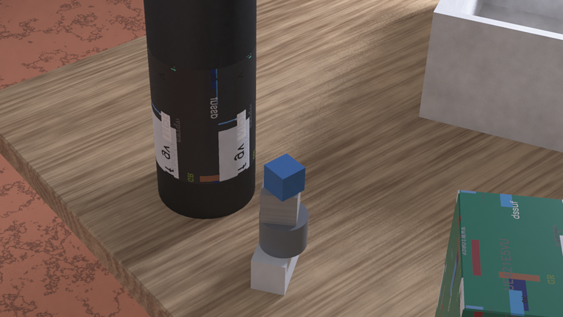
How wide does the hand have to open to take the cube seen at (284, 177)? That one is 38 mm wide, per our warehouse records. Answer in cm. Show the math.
Actual span = 3.8 cm (your figure)
Answer: 3.8 cm
